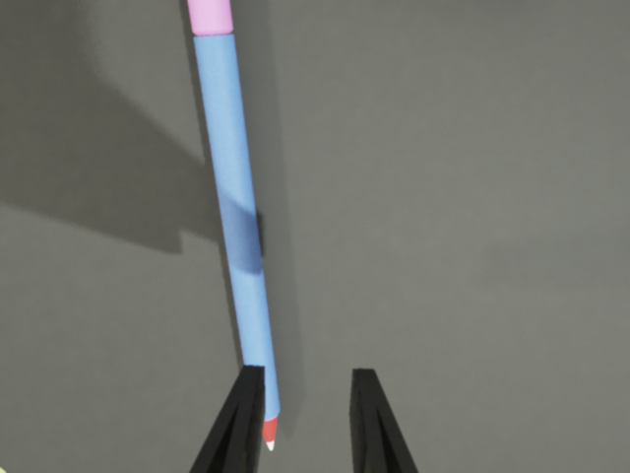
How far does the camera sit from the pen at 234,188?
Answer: around 11.1 centimeters
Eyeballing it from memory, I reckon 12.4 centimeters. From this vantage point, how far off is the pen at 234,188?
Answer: around 11.1 centimeters
